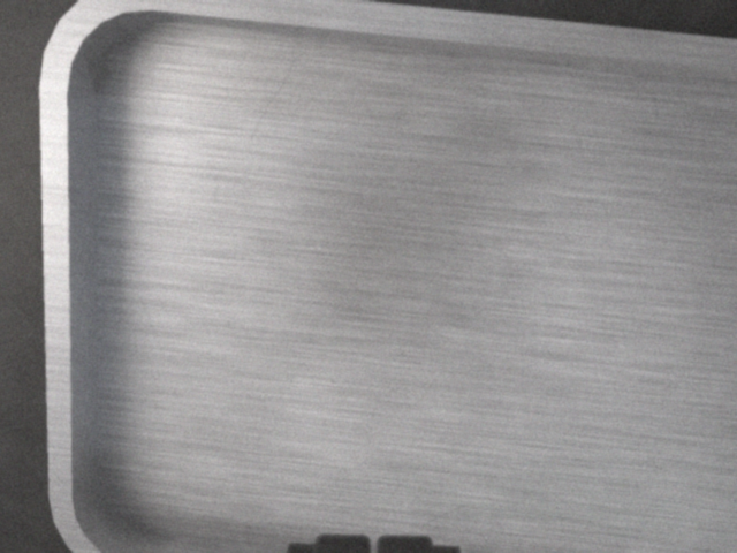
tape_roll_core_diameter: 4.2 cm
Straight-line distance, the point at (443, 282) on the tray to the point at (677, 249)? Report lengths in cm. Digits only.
6.1
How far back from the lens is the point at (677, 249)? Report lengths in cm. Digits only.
15.6
